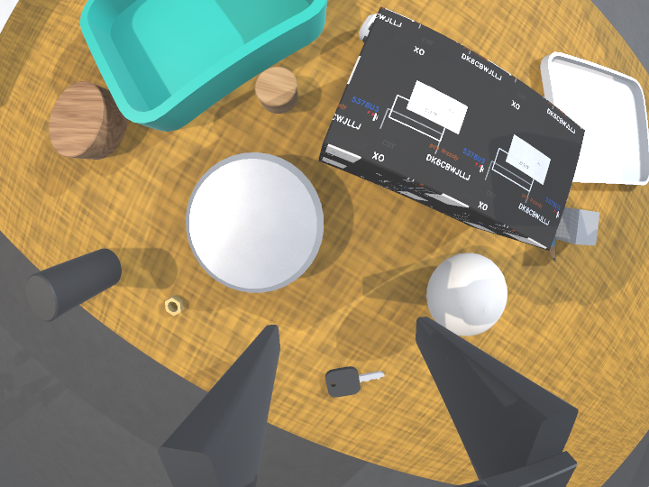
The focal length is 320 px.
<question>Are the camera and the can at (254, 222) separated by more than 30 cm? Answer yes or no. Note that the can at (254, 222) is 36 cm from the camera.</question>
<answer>yes</answer>
